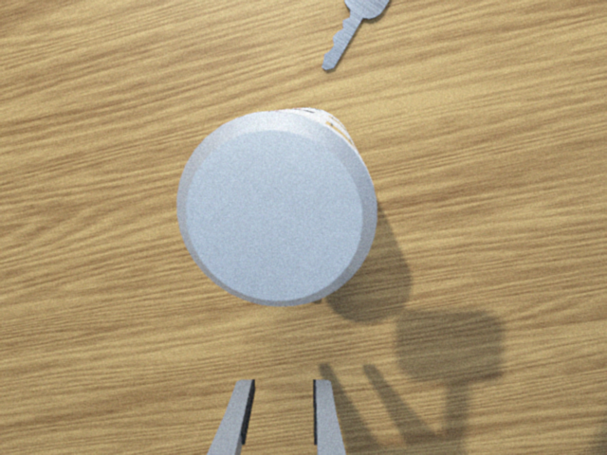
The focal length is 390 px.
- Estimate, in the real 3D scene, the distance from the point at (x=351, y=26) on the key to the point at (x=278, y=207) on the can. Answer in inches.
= 5.8
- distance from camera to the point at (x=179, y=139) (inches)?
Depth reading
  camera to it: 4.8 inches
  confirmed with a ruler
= 4.8
